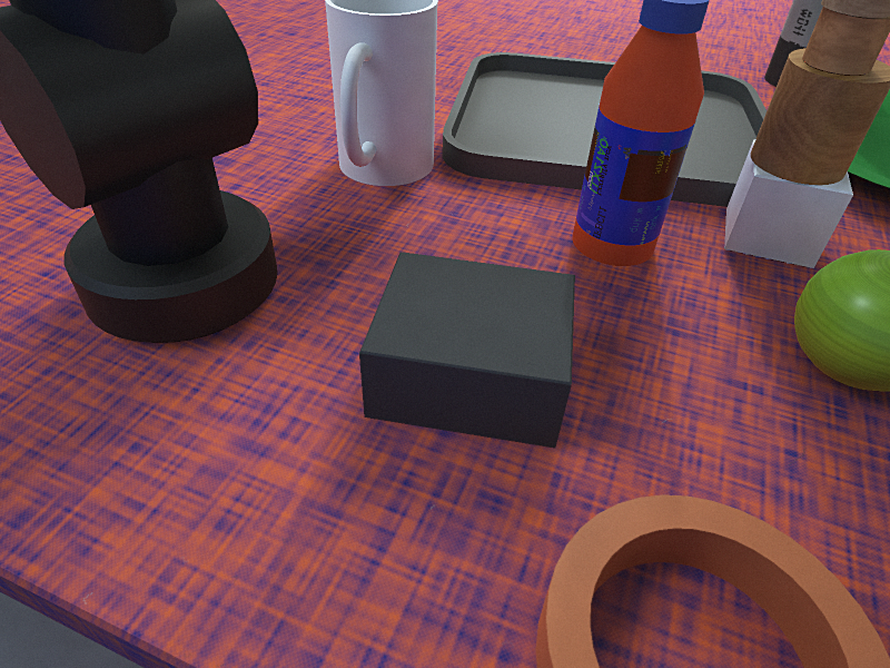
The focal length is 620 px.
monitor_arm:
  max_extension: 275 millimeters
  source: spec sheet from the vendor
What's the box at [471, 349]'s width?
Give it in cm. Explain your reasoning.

Depth ≈ 25.3 cm
Opposite edges: (369, 329), (571, 362)
Span in the image = sqrt((571 - 369)^2 + (362 - 329)^2) = 205 px
Real span = depth * span in the image / focal length = 25.3 * 205 / 620 = 8.4 cm
